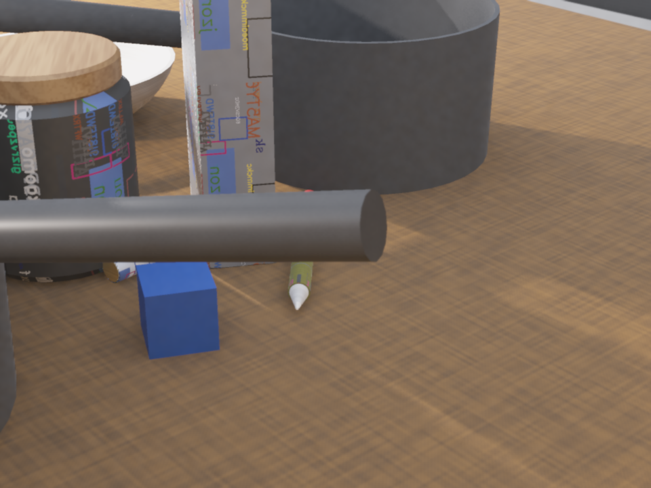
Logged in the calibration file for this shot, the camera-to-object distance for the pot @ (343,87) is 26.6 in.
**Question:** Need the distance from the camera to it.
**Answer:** 26.6 in

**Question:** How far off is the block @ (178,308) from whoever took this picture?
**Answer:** 20.8 in

